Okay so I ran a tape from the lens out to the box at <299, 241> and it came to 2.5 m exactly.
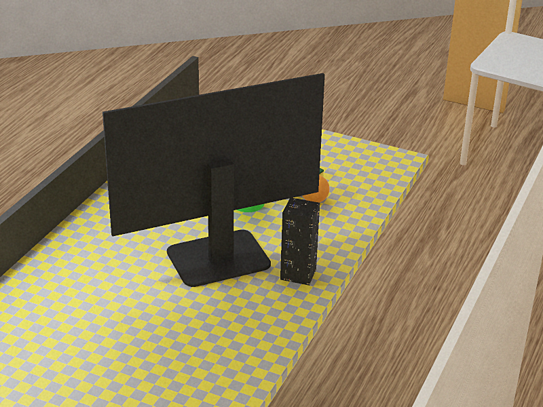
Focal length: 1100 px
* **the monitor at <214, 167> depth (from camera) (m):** 2.46
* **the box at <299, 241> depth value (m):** 2.5
